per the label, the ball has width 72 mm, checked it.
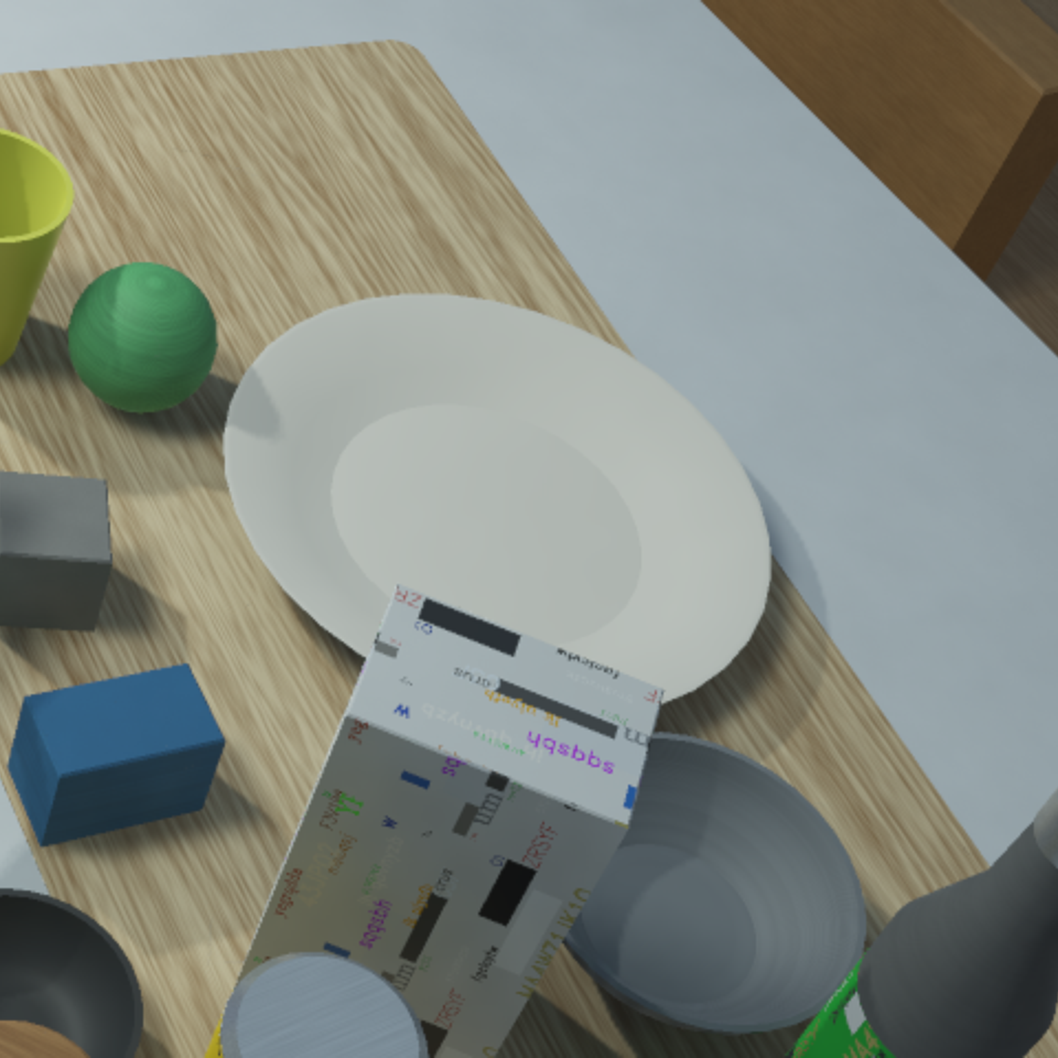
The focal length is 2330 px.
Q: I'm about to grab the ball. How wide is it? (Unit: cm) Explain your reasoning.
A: True size = 7.2 cm, as given
No estimate is needed, so the answer is 7.2 cm.
